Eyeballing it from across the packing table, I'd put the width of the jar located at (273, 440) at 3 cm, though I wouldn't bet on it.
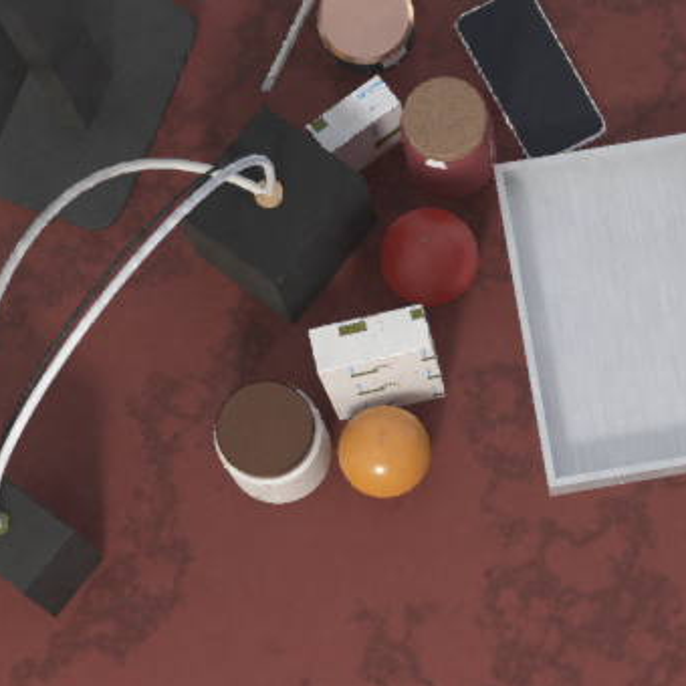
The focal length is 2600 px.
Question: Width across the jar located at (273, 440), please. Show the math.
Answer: Depth ≈ 214.0 cm
Edges: (228, 470), (316, 412)
Apparent span = √((316 − 228)² + (470 − 412)²) = 105 px
True span = depth × apparent span ÷ focal length = 214.0 × 105 ÷ 2600 = 8.6 cm
